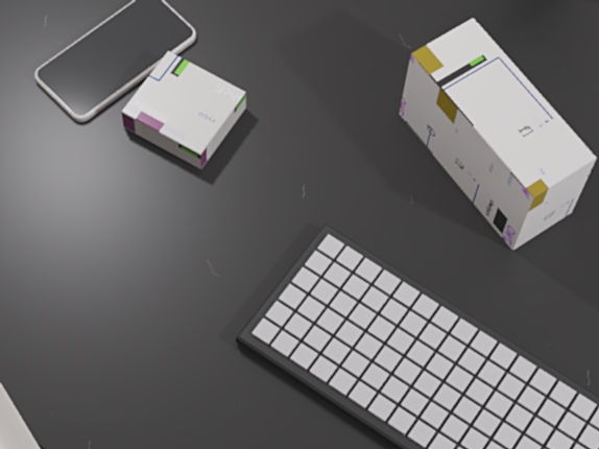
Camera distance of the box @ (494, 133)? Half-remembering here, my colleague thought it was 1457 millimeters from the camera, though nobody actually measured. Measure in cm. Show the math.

True size: about 19.1 cm
Endpoints: (424, 47), (565, 216)
Size in the image = sqrt((565 - 424)^2 + (216 - 47)^2) = 220 px
Focal length: about 1420 px
Distance = focal length * true size / size in the image = 1420 * 19.1 / 220 = 123.3 cm
